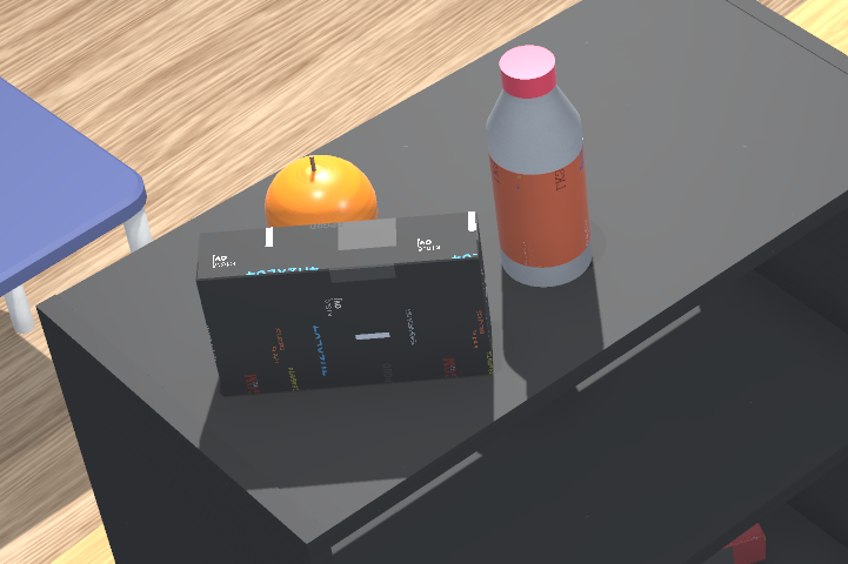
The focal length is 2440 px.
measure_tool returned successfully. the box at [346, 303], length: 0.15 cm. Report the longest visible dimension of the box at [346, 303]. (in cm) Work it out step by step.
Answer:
0.15 cm can't be right, so I'll go by the picture.
Depth ≈ 129.8 cm
Opposite edges: (205, 315), (486, 292)
Span in the image = √((486 - 205)² + (315 - 292)²) = 282 px
Real span = depth × span in the image / focal length = 129.8 × 282 / 2440 = 15.0 cm
